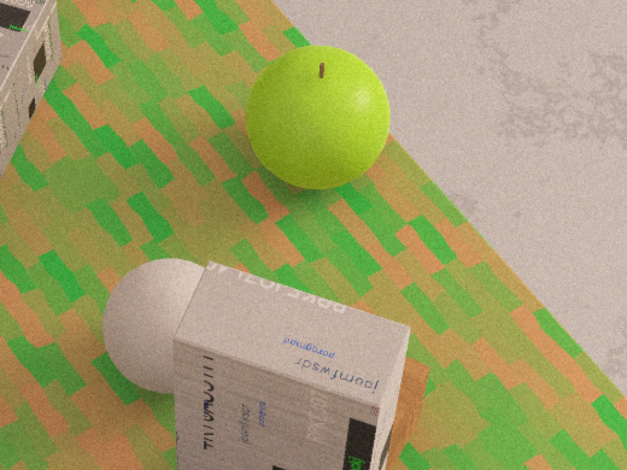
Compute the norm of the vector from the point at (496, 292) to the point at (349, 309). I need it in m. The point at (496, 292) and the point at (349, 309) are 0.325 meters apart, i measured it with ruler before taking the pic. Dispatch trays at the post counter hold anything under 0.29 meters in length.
0.325 meters
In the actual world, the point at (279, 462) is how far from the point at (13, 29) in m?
Approx. 0.414 meters
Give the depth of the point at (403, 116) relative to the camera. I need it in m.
Approx. 2.672 meters
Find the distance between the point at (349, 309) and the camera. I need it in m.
Approx. 0.998 meters
